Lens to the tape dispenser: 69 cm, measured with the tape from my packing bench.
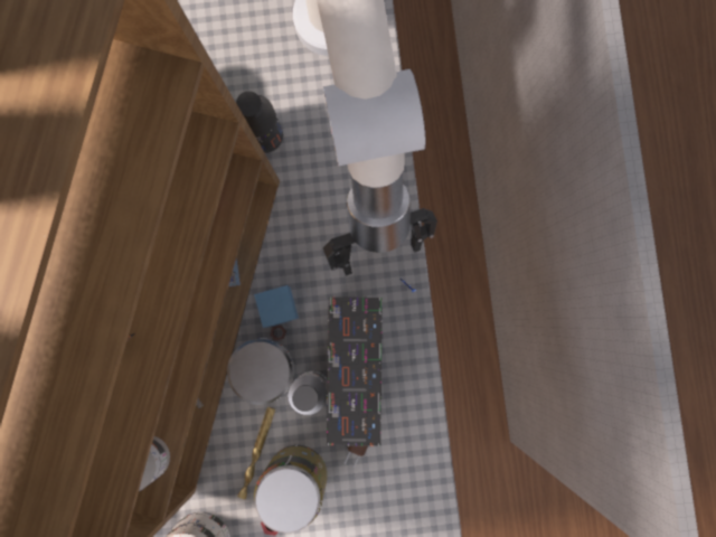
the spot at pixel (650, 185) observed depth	199 cm
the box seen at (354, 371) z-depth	83 cm
